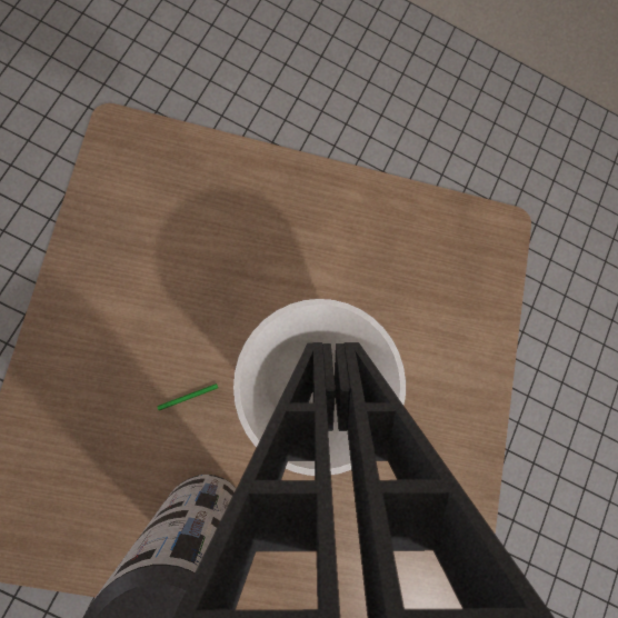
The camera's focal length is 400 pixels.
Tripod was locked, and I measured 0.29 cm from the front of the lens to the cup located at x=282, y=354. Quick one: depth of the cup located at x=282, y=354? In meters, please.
I think there's been a mix-up: it looks like 0.29 m, not 0.29 cm.
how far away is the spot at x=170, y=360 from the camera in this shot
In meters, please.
About 0.28 m.
